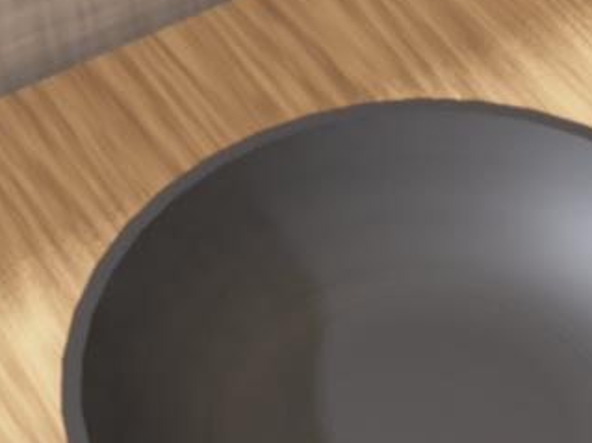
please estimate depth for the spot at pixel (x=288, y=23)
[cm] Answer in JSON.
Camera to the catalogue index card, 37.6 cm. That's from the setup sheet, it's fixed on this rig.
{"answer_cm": 38.5}

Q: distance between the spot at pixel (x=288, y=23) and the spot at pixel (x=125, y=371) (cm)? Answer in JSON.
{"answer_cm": 10}

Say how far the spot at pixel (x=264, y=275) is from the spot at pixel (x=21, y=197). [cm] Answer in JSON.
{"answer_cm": 5.4}

